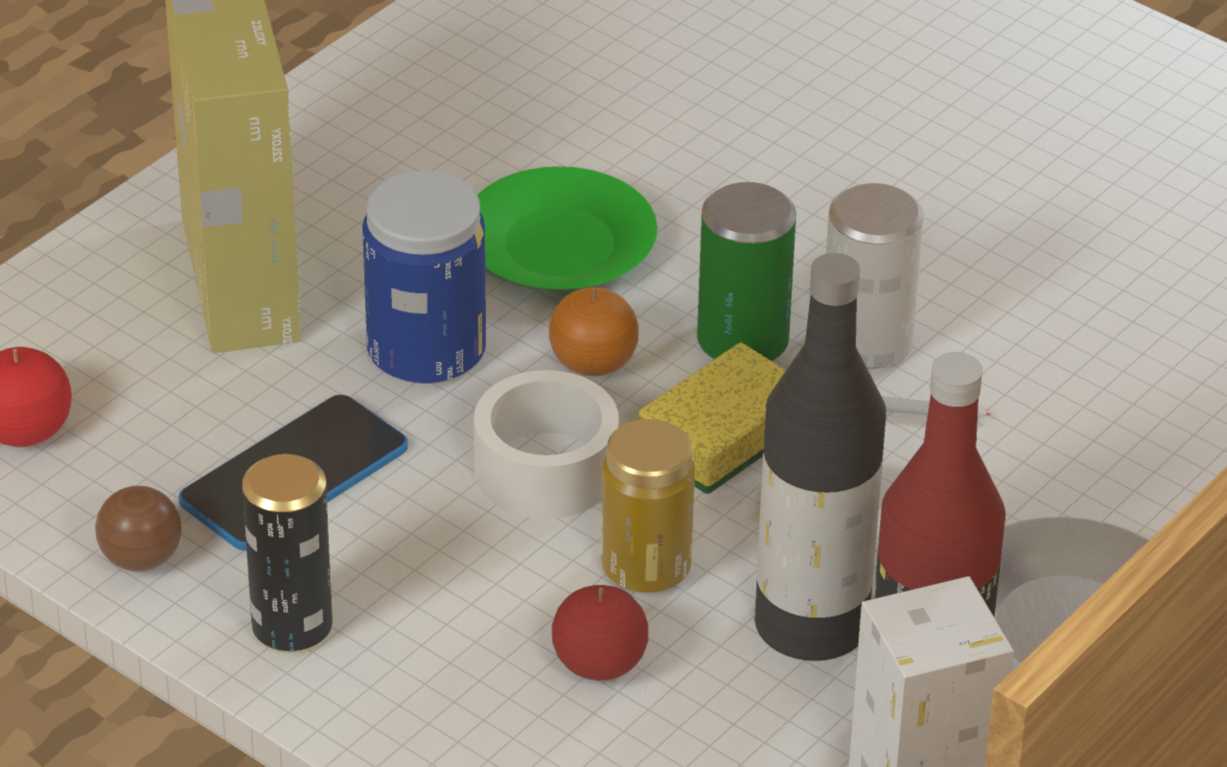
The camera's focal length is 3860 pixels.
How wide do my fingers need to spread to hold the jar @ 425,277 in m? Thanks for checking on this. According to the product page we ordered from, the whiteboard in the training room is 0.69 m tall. 0.08
